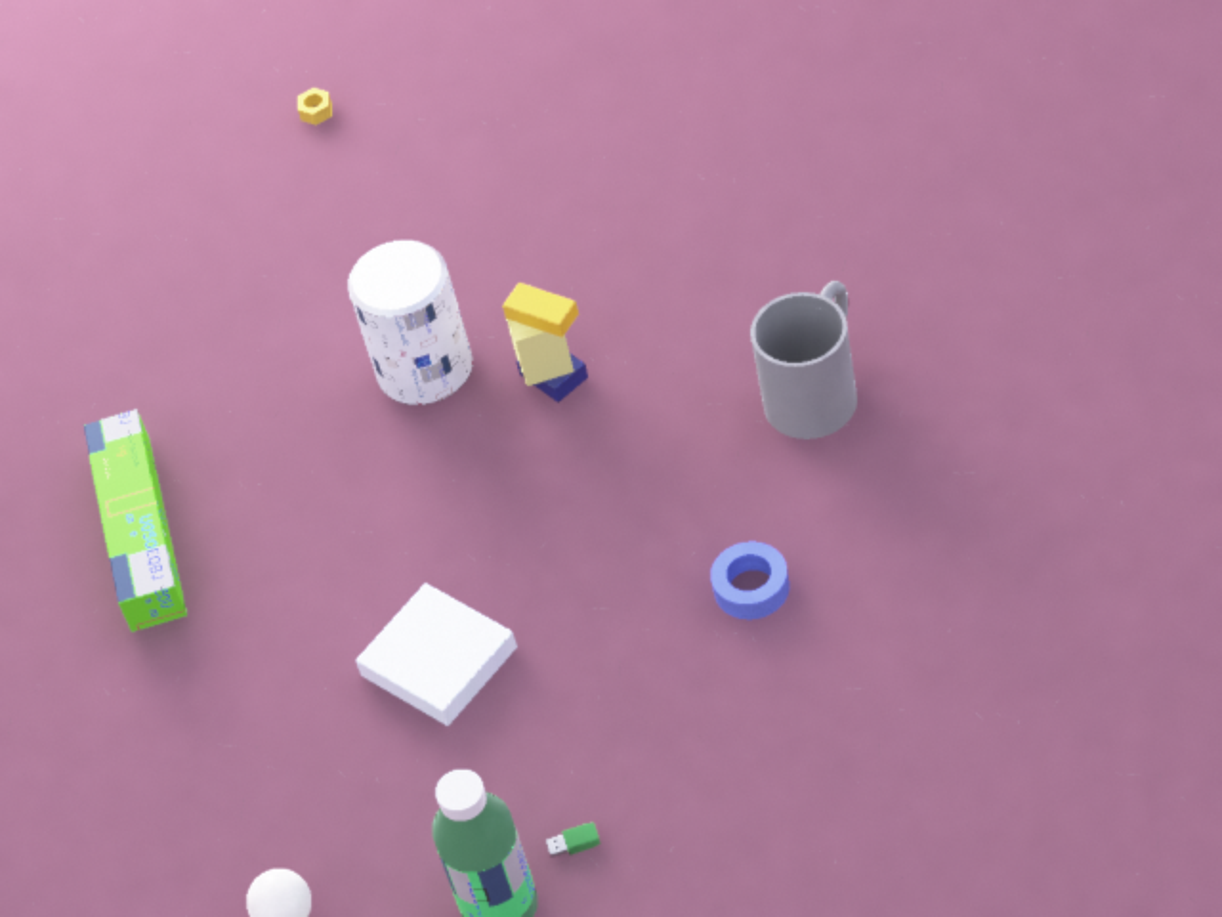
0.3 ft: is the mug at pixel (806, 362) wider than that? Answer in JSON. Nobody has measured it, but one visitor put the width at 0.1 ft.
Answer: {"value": false}
